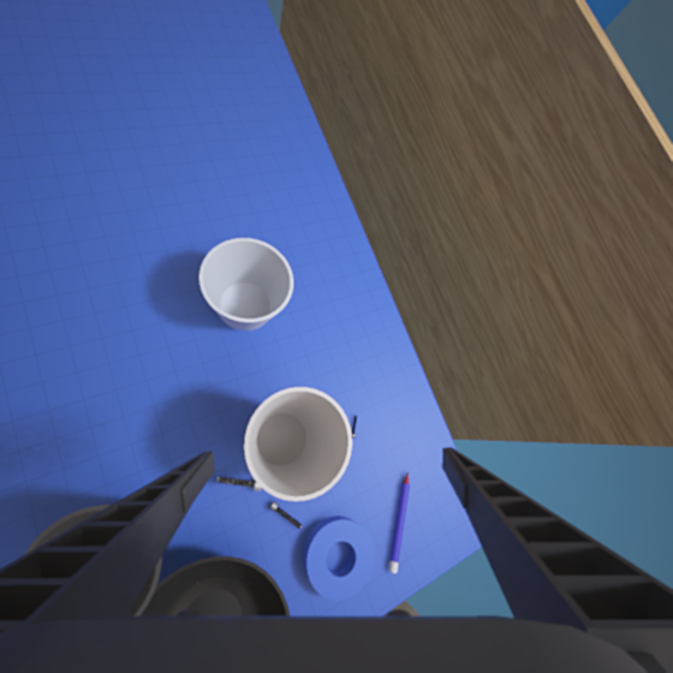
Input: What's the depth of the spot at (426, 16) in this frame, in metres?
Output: 0.642 metres
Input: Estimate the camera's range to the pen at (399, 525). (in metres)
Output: 0.376 metres
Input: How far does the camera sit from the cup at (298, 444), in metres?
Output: 0.373 metres
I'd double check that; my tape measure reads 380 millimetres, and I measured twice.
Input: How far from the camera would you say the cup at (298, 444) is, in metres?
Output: 0.38 metres
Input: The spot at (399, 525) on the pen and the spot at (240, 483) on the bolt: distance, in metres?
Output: 0.185 metres
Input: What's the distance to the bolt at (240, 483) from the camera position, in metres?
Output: 0.348 metres
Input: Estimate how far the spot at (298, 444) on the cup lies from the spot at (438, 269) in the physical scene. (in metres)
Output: 0.61 metres
